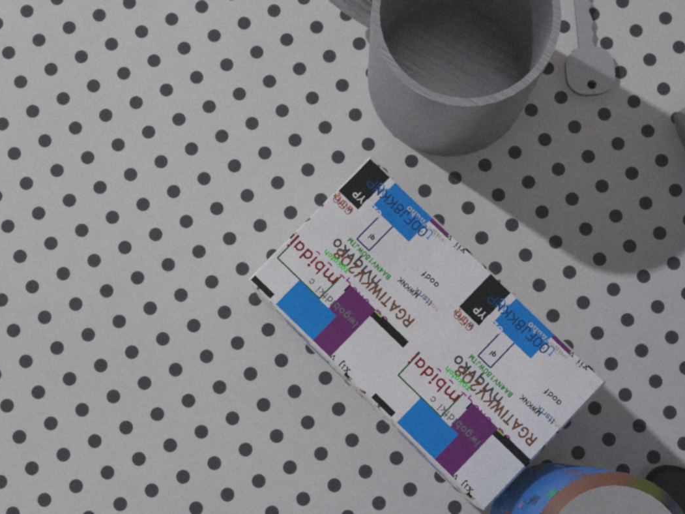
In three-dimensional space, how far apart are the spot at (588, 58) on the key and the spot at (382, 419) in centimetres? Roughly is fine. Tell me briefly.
The distance is about 18 cm.

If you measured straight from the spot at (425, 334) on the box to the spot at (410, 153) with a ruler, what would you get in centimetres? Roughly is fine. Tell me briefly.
My estimate is 11 cm.

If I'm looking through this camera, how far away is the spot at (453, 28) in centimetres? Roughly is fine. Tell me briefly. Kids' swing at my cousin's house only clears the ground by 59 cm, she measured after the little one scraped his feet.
That's 58 cm.

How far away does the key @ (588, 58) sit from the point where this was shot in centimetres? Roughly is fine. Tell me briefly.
The camera is 58 cm from the key @ (588, 58).

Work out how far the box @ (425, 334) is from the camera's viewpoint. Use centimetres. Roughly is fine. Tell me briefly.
Approximately 49 cm.

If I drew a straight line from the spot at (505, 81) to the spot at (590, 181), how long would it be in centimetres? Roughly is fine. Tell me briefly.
Approximately 6 cm.

